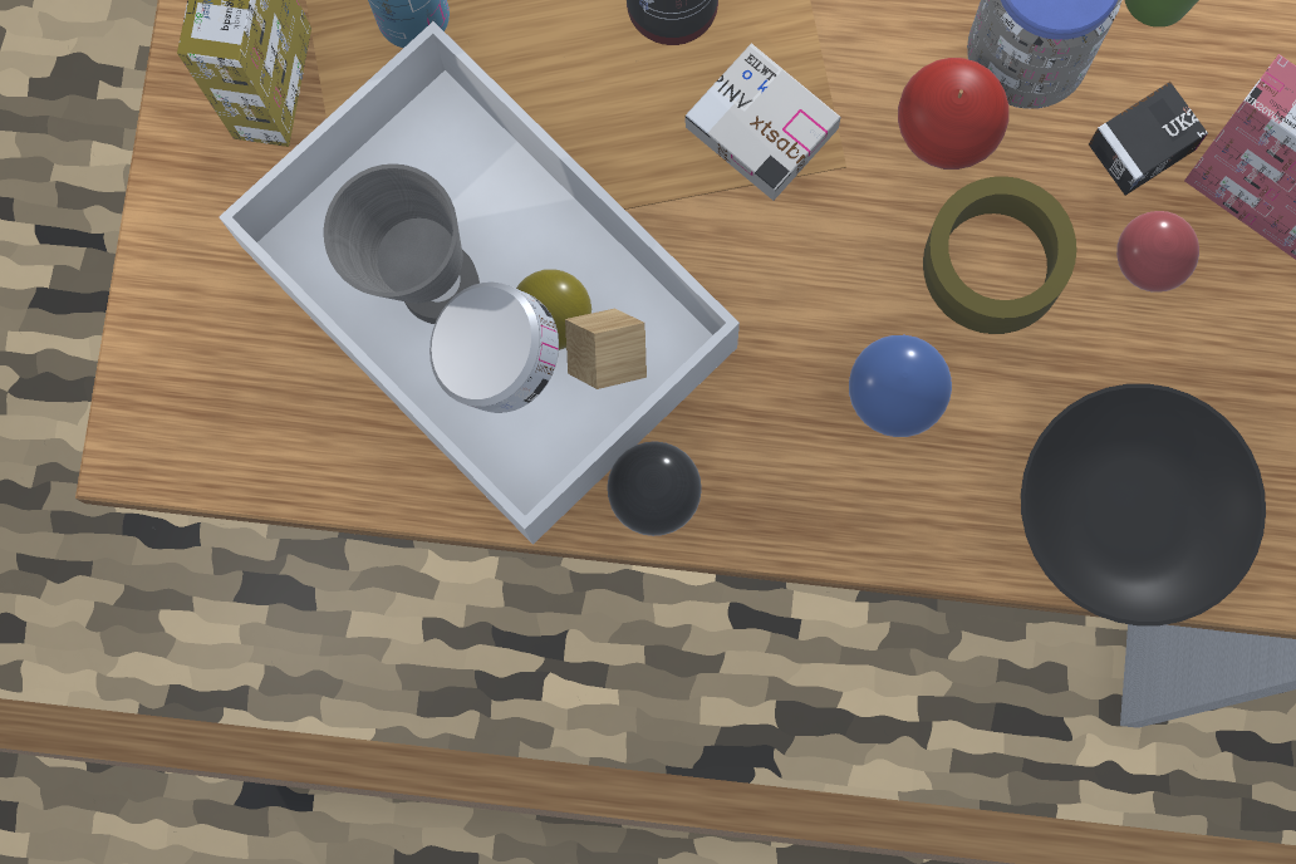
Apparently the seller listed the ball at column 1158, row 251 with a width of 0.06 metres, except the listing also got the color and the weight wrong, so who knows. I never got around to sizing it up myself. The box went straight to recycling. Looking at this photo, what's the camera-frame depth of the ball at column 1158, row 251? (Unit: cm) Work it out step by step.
Physical size ≈ 5.5 cm
Edges: (1117, 251), (1198, 251)
Size in the image = 1198 - 1117 = 81 px
Focal length ≈ 2140 px
Distance = focal length · physical size / size in the image = 2140 · 5.5 / 81 = 145.3 cm
